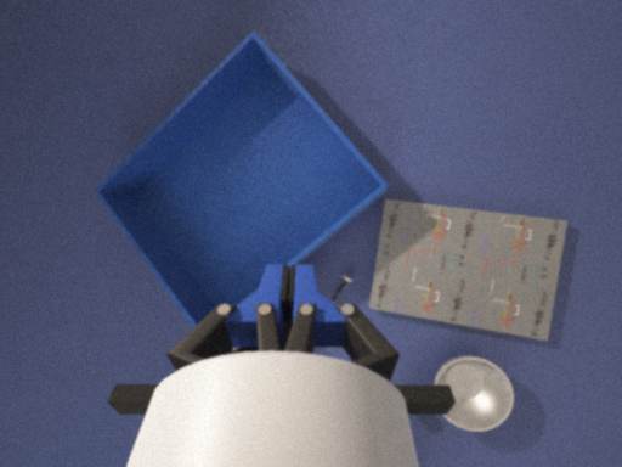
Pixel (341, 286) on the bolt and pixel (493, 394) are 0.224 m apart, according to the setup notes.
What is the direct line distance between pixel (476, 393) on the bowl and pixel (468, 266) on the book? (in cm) About 16.1 cm.
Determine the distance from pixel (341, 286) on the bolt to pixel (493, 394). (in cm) 22.4 cm.
